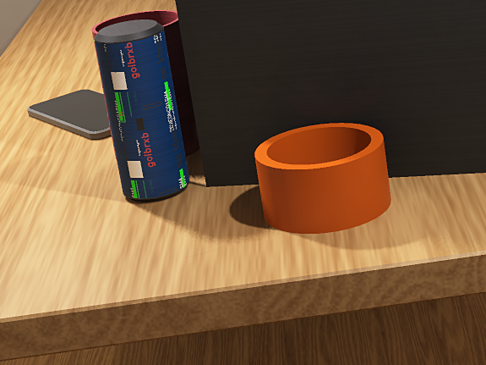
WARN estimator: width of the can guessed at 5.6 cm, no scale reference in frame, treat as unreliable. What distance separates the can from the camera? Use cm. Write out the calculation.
Physical size ~ 5.2 cm
Edges: (109, 117), (176, 104)
Size in pixels = sqrt((176 - 109)**2 + (117 - 104)**2) = 68 px
Focal length ~ 1290 px
Distance = focal length * physical size / size in pixels = 1290 * 5.2 / 68 = 98.6 cm
